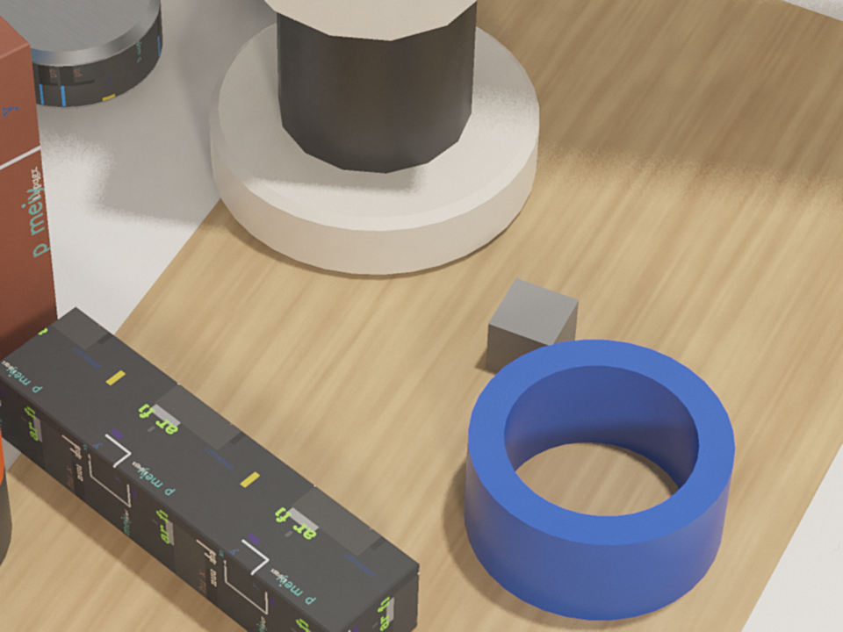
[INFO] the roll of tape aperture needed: 10 cm
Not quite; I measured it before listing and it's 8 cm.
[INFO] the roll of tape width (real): 8 cm
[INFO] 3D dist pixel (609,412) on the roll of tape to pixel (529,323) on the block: 4 cm
